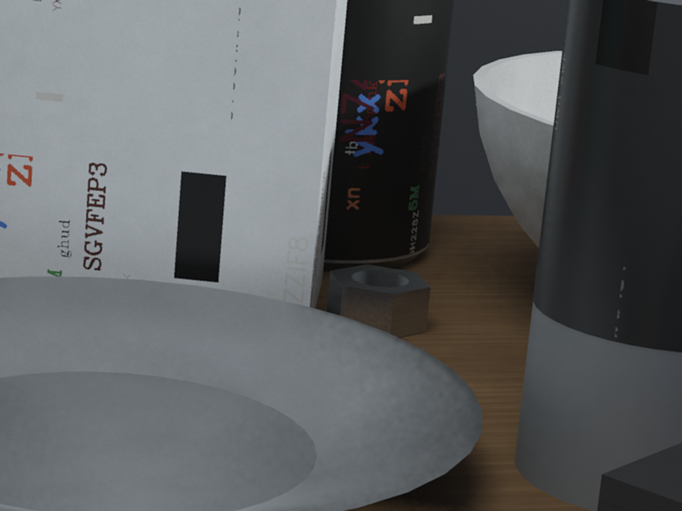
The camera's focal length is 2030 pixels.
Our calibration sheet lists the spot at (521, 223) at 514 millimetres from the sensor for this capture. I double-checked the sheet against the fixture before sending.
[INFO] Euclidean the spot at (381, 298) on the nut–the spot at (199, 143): 60 millimetres
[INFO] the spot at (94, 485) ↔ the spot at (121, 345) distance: 75 millimetres
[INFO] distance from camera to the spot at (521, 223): 514 millimetres
